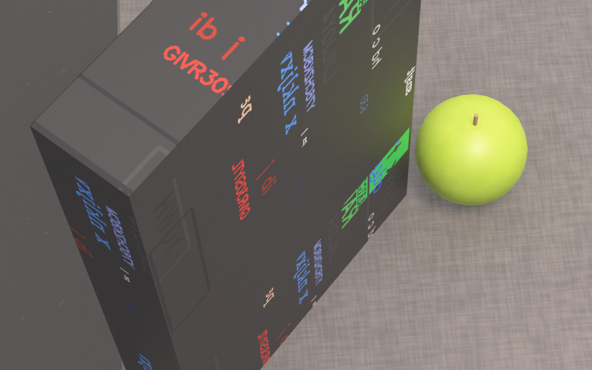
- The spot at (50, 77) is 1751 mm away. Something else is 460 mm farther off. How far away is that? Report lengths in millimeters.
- 2211 mm
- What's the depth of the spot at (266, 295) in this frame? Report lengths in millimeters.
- 756 mm
